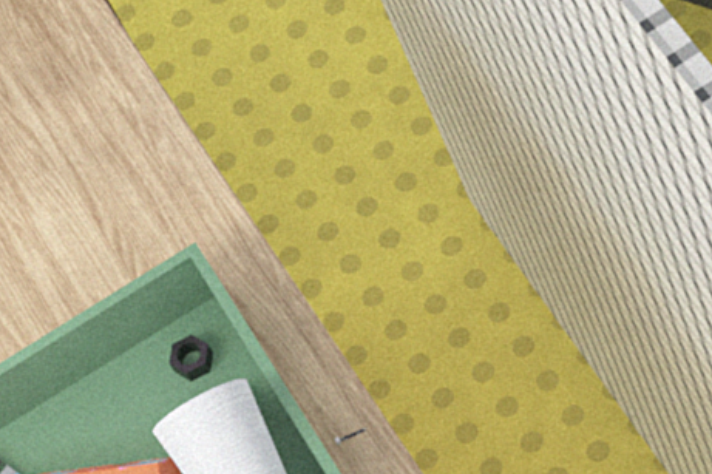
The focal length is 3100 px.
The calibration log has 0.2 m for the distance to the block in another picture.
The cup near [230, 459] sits 2.44 m from the camera.
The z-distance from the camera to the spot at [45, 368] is 2.61 m.
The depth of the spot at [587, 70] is 2.35 m.
